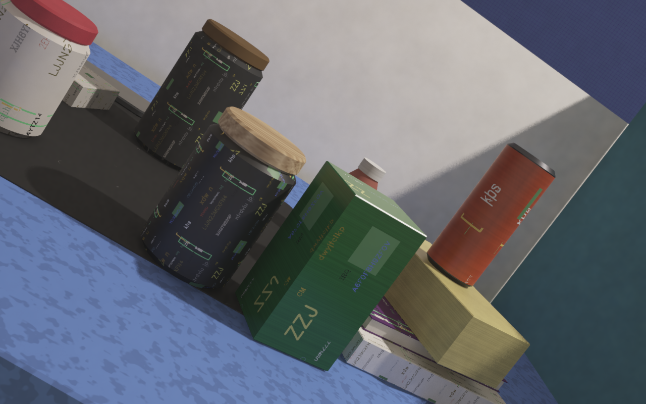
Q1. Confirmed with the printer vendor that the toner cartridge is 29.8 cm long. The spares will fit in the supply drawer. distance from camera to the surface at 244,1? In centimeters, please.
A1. Estimated at 118 cm.

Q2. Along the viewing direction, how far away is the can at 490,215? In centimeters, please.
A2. It's about 69.9 cm away.

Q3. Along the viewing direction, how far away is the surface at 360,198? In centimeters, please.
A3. 54.1 cm.

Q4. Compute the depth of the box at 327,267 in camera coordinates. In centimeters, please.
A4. 55.7 cm, roughly.

